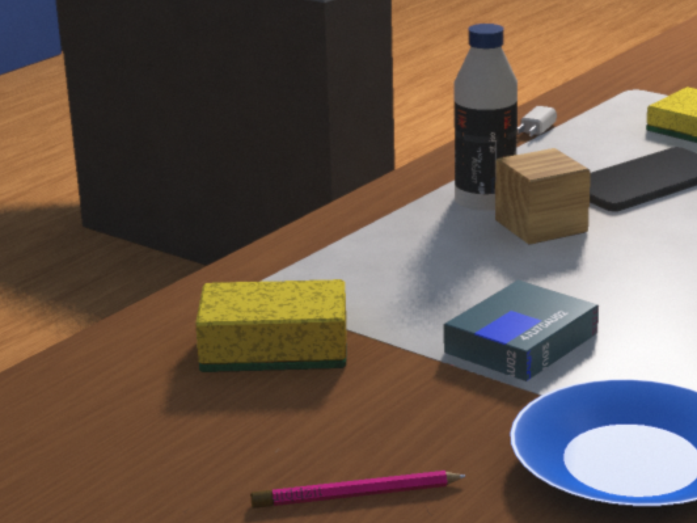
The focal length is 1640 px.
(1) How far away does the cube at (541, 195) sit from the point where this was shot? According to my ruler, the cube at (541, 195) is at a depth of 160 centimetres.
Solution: 160 centimetres
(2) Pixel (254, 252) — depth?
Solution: 162.4 centimetres
